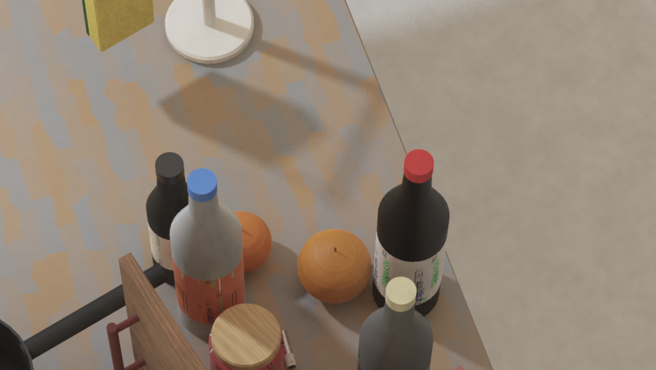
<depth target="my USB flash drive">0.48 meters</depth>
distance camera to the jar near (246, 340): 2.34 meters
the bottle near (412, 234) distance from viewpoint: 2.29 meters
